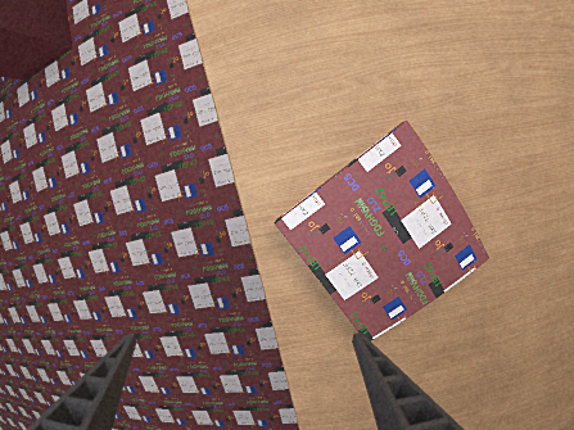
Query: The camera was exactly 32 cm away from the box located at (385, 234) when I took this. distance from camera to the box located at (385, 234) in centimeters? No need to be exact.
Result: 32 cm
